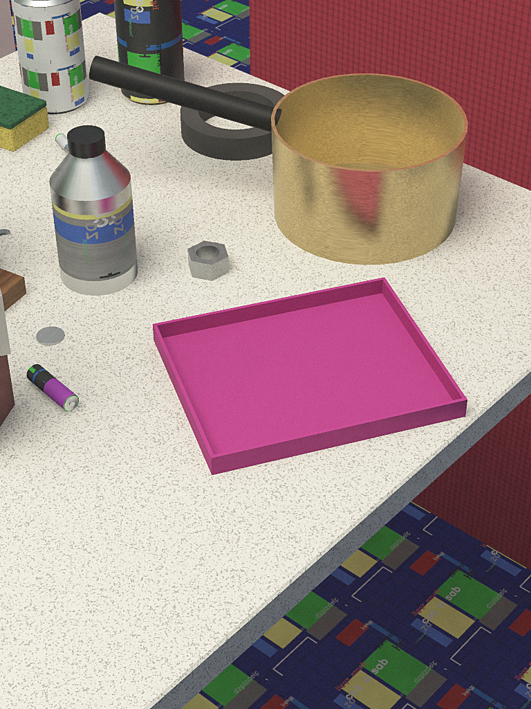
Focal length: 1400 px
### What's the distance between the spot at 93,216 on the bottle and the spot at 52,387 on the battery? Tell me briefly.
The distance is about 152 millimeters.

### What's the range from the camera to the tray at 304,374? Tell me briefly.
Roughly 1090 millimeters.

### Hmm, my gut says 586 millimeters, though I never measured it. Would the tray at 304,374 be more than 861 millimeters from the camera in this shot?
Yep.

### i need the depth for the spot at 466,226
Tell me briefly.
Somewhere near 1254 millimeters.

